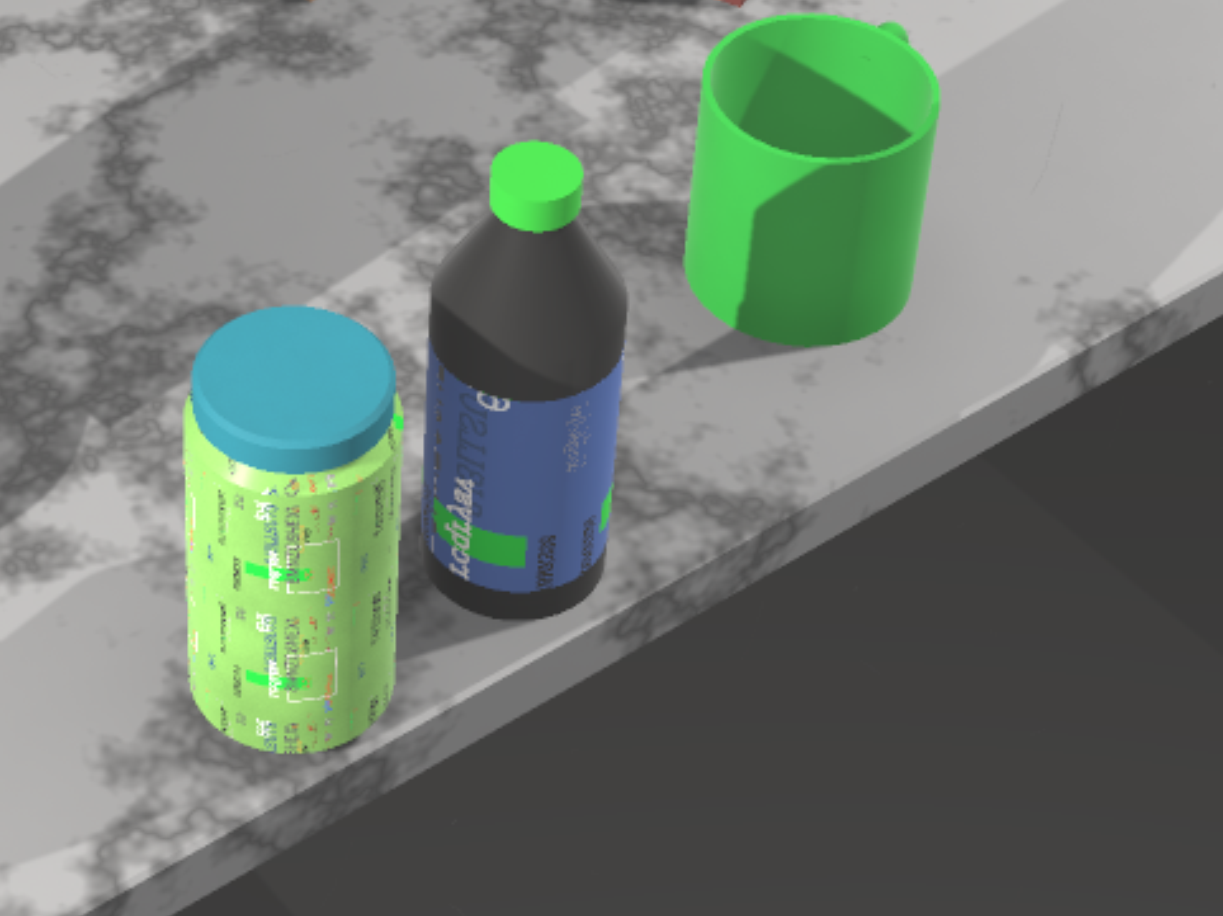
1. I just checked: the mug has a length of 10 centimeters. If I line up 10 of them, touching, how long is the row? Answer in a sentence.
It works out to 100 centimeters.
